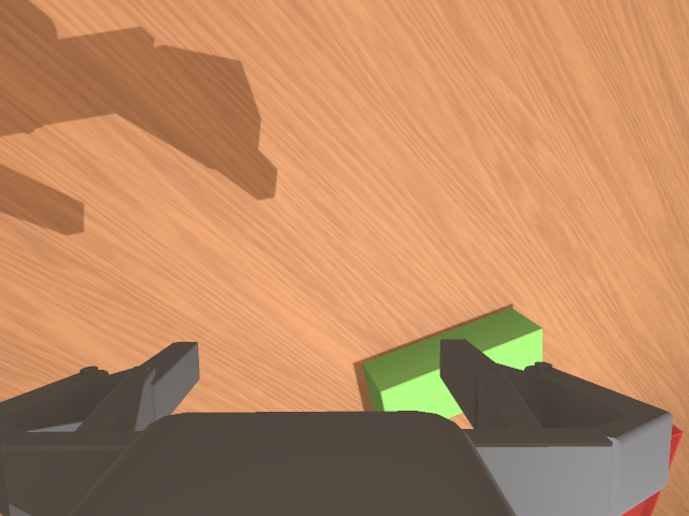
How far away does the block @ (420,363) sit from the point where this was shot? Relative to the camera, the block @ (420,363) sits at a depth of 306 millimetres.
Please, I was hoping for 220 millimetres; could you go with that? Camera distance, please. The distance from the camera to the block @ (420,363) is 306 millimetres.
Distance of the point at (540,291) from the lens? The point at (540,291) sits 353 millimetres from the camera.
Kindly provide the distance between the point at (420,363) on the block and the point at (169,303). The segment joining the point at (420,363) on the block and the point at (169,303) has a length of 181 millimetres.
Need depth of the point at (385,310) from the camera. Along the camera's viewing axis, the point at (385,310) is 309 millimetres out.
